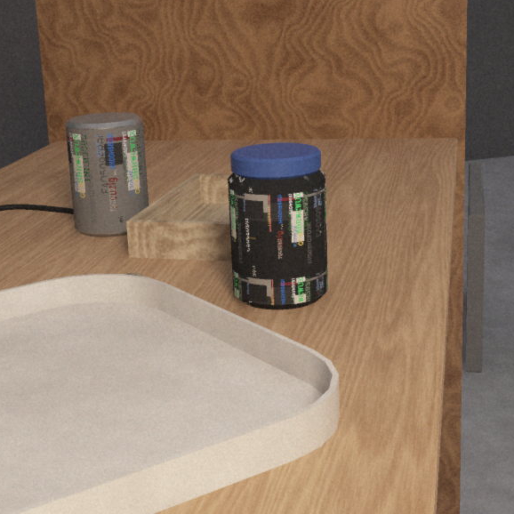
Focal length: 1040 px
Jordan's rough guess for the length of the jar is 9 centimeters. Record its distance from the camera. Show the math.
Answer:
Physical size: about 12.5 cm
Edges: (275, 143), (279, 308)
Size in pixels = sqrt((279 - 275)^2 + (308 - 143)^2) = 165 px
Depth = focal length * physical size / size in pixels = 1040 * 12.5 / 165 = 78.8 cm
